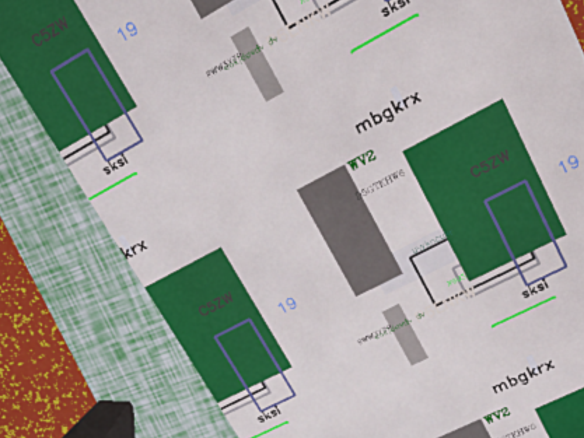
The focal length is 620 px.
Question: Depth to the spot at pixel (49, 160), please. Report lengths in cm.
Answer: The depth is 27.2 cm.

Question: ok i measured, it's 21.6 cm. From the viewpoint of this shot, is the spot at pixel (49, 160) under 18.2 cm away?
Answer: no

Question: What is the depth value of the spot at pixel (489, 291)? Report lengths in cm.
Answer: Depth: 21.4 cm.

